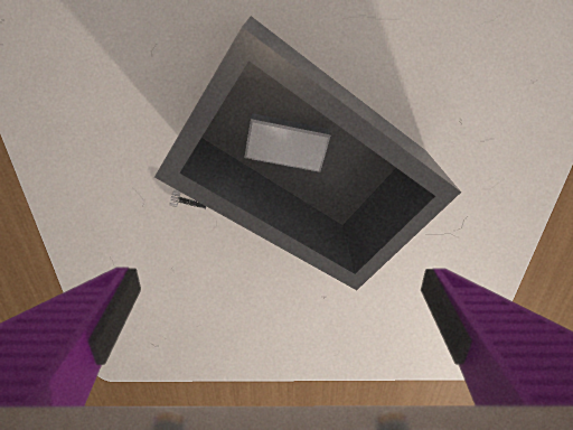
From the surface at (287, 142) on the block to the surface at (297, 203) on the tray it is 3.8 cm.
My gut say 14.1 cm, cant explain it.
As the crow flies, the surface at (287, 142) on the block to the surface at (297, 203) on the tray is 3.8 cm.
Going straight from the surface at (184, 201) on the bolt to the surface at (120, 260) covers 6.9 cm.
